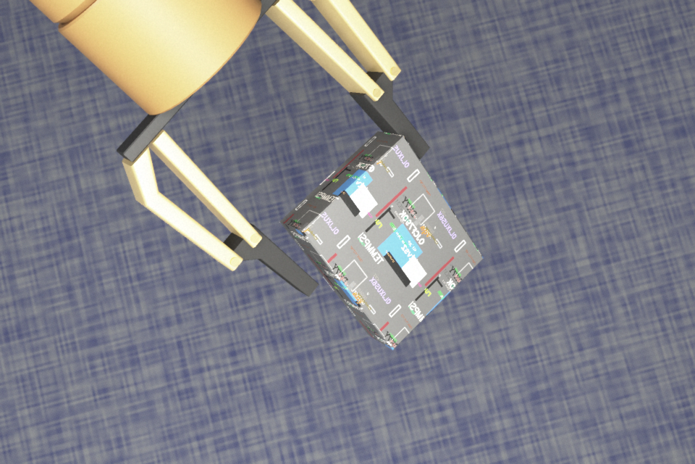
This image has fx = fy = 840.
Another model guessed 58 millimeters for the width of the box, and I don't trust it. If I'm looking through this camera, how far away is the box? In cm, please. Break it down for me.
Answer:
Actual span ≈ 7.8 cm
Endpoints: (329, 284), (443, 195)
Span in pixels = √((443 − 329)² + (284 − 195)²) = 145 px
Distance = focal length × actual span / span in pixels = 840 × 7.8 / 145 = 45.2 cm
